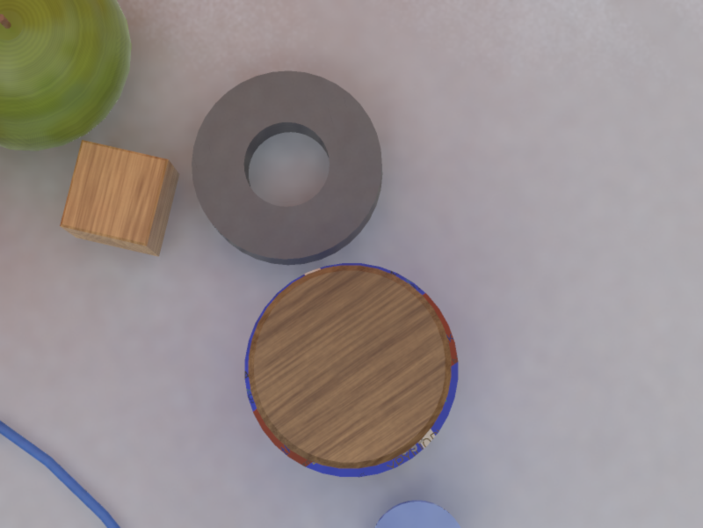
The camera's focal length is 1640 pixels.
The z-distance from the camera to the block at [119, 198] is 0.6 m.
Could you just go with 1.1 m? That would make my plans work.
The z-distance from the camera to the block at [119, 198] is 0.6 m.
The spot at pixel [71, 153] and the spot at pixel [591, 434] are 0.23 m apart.
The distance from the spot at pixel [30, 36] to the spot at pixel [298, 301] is 0.14 m.
